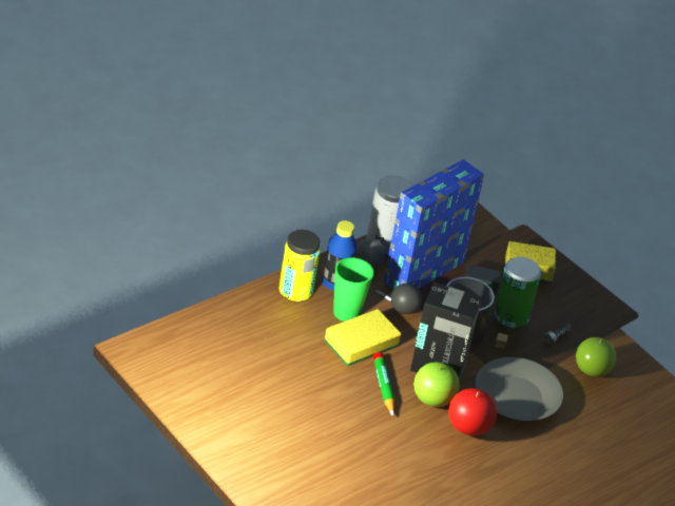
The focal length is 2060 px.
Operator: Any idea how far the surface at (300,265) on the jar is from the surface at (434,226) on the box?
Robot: 0.25 m
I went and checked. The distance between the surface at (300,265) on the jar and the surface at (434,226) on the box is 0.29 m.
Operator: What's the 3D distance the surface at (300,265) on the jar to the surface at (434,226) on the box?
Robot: 0.29 m
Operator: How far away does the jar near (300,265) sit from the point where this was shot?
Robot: 4.21 m
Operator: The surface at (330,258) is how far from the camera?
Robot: 4.28 m
